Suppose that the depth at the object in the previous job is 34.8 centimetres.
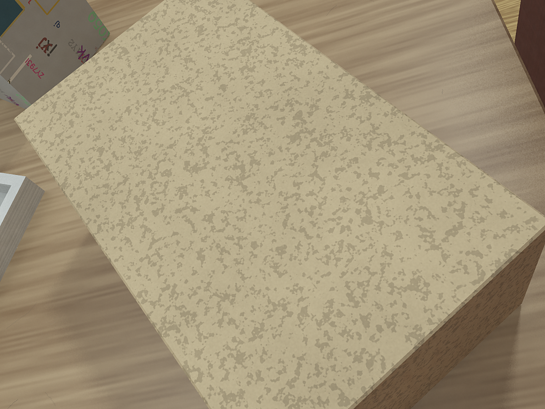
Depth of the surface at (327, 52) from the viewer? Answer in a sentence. The camera is 30.7 centimetres from the surface at (327, 52).
